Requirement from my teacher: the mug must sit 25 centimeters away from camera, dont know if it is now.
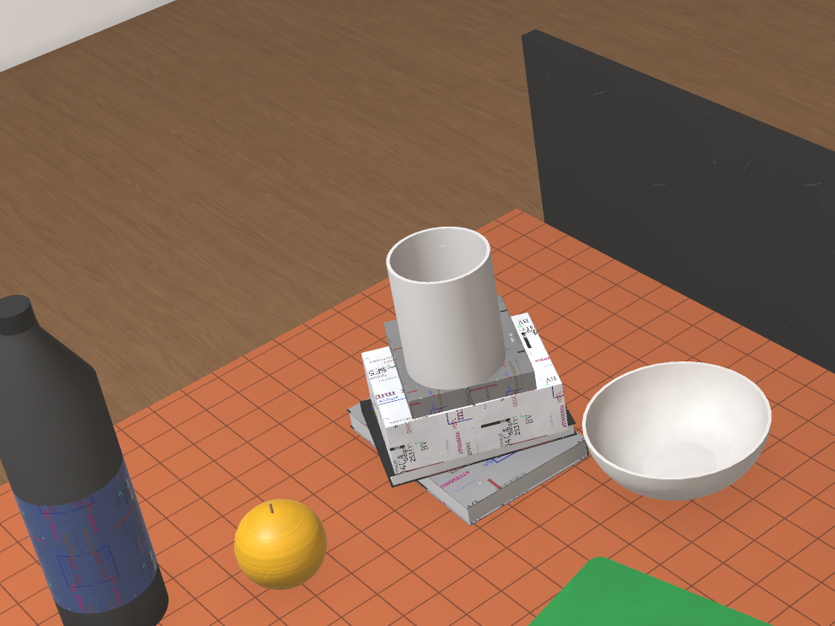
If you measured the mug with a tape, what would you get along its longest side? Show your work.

Distance ≈ 146.1 cm
Opposite edges: (433, 227), (460, 388)
Size in the image = sqrt((460 - 433)^2 + (388 - 227)^2) = 163 px
Focal length ≈ 1720 px
Physical size = distance * size in the image / focal length = 146.1 * 163 / 1720 = 13.8 cm
